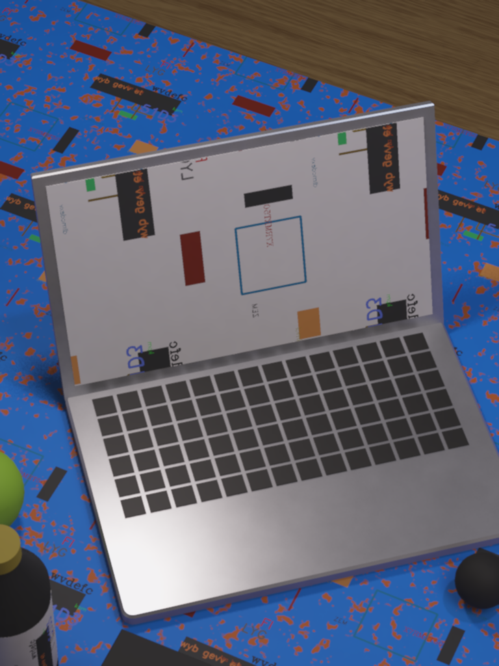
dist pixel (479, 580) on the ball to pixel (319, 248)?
Approximately 0.29 m.
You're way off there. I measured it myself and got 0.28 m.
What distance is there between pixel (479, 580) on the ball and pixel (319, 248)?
0.28 m.
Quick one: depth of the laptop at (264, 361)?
Approximately 1.57 m.
